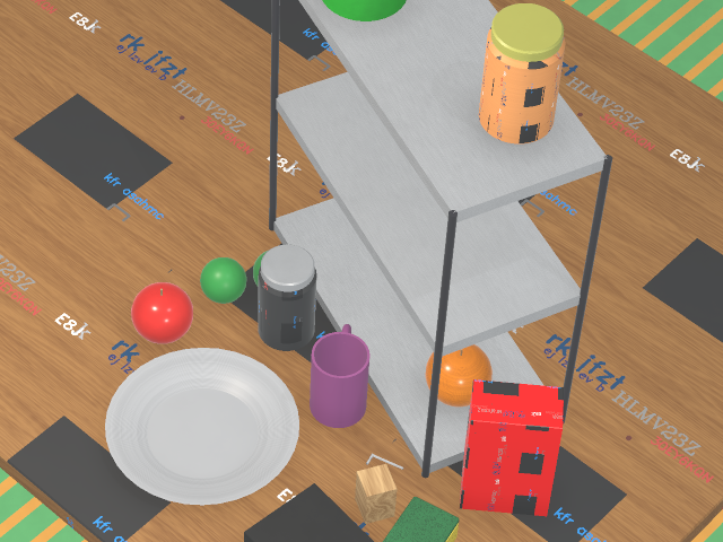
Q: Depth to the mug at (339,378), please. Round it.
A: 2.6 m
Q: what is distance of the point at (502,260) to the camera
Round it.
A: 2.6 m
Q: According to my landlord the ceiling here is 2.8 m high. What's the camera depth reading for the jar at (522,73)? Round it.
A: 2.3 m
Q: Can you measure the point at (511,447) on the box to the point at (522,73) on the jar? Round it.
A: 0.5 m
